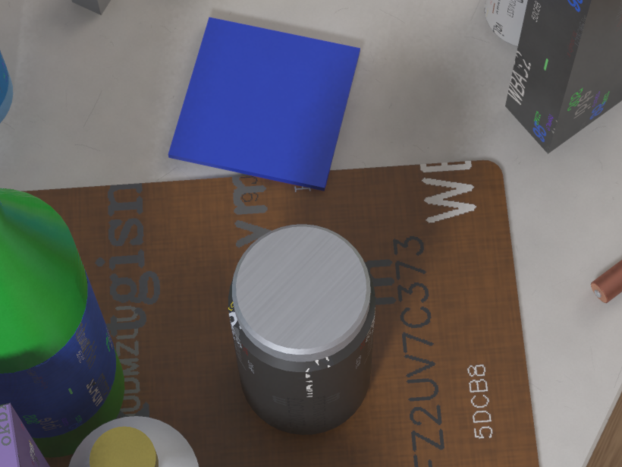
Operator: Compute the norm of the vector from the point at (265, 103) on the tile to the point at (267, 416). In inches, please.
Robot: 7.6 inches
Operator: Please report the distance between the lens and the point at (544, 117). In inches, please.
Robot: 36.9 inches
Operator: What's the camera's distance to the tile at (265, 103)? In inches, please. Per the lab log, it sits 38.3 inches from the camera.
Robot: 38.3 inches
